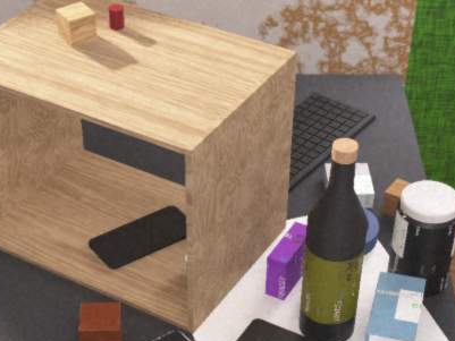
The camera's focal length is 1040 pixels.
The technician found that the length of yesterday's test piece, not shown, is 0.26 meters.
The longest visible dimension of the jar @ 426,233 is 0.13 meters.
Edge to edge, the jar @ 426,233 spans 0.08 meters.
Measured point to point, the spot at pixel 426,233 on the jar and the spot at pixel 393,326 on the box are 0.15 meters apart.
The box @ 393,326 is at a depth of 1.33 meters.
